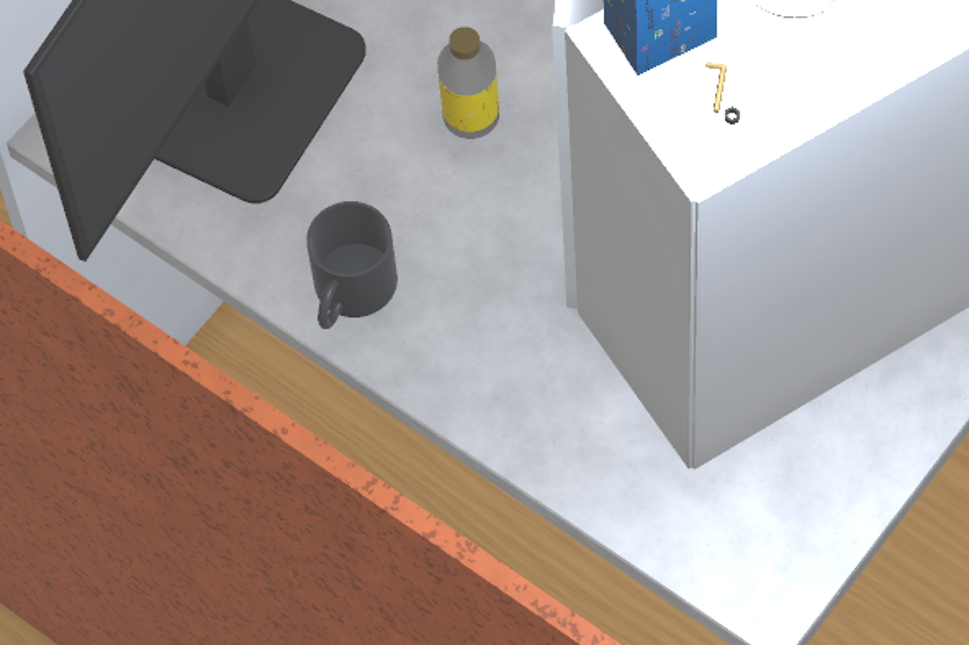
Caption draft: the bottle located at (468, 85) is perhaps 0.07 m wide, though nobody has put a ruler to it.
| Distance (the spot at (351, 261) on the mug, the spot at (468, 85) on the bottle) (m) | 0.21 |
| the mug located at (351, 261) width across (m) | 0.08 |
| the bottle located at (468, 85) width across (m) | 0.06 |
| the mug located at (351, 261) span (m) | 0.11 |
